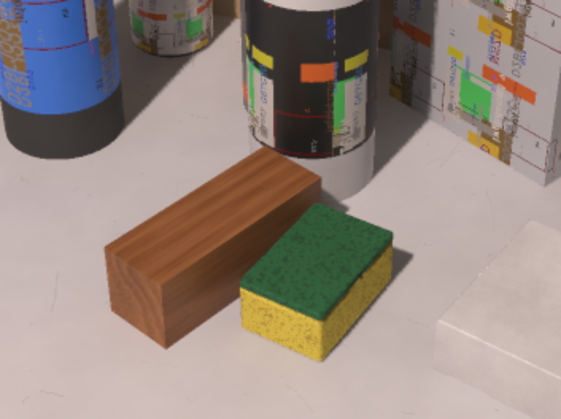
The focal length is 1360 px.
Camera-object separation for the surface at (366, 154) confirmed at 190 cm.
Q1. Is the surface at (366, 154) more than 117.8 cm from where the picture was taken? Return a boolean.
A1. True

